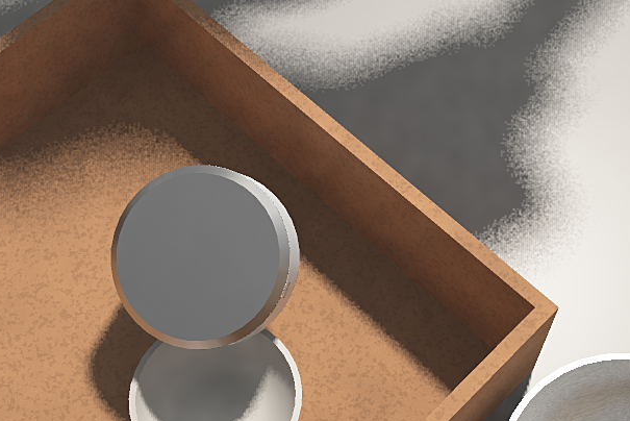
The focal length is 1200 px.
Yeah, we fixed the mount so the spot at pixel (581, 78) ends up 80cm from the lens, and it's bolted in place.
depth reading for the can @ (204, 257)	63cm.
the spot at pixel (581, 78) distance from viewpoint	80cm.
